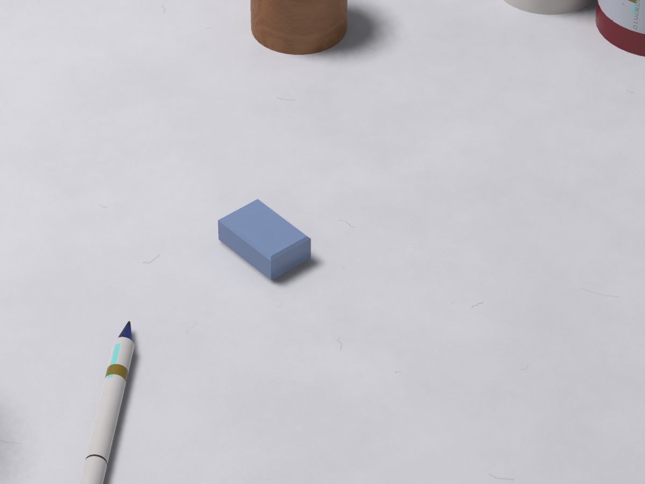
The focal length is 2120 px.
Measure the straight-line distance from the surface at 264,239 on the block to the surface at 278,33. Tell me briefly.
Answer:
About 179 mm.
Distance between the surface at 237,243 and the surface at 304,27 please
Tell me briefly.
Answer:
Straight line: 175 mm.
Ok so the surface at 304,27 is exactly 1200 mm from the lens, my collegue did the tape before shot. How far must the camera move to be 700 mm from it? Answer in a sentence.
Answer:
It works out to 500 mm.
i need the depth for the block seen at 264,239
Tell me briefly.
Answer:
Depth: 1063 mm.
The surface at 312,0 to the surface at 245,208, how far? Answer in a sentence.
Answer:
I get 164 mm.
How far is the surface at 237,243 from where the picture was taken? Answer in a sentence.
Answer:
The depth is 1071 mm.
